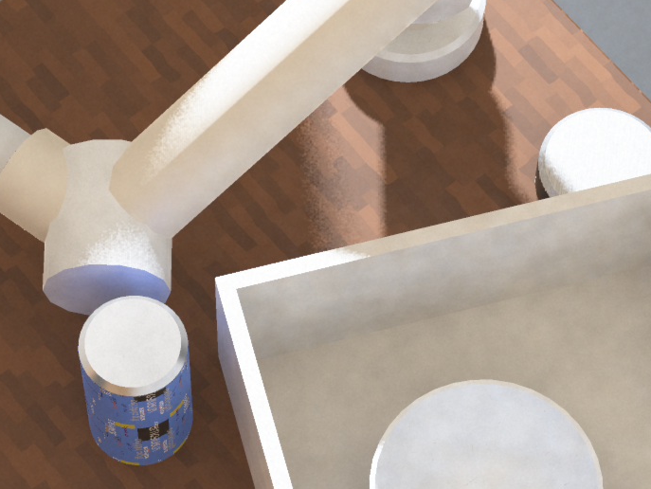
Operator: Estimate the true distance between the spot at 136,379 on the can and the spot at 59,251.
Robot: 0.11 meters.
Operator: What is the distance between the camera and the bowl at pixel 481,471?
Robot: 1.87 meters.
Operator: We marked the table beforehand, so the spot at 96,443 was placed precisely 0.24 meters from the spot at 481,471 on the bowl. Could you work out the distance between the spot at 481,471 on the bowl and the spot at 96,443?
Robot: 0.24 meters.
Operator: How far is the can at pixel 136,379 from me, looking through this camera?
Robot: 1.74 meters.
